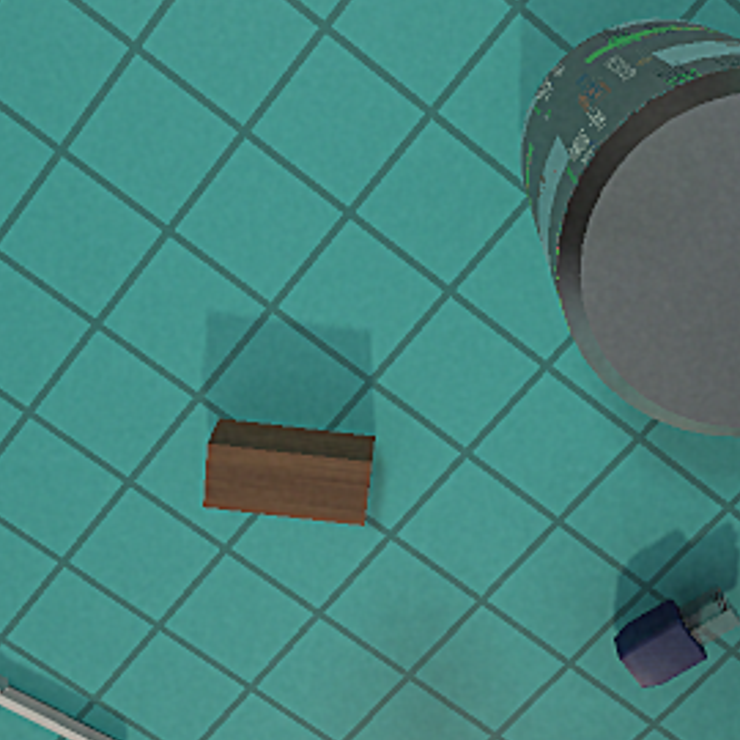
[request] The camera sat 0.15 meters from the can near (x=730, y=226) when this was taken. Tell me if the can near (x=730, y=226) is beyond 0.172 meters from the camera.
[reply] no
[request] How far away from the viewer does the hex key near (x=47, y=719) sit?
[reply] Seen from the camera, the hex key near (x=47, y=719) lies at a depth of 0.295 meters.
